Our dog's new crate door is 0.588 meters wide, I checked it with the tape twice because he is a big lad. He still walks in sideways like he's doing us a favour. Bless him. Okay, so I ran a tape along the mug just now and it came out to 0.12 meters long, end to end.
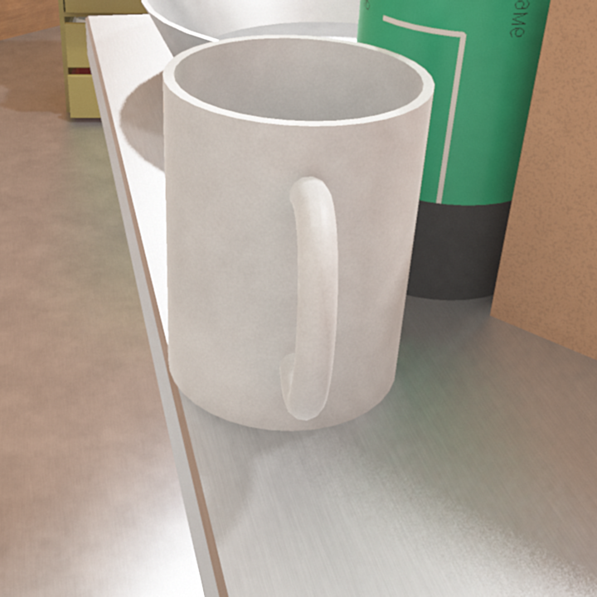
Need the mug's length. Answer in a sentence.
Along its longest axis, the mug measures 0.12 meters.
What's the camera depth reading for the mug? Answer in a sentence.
Seen from the camera, the mug lies at a depth of 0.25 meters.
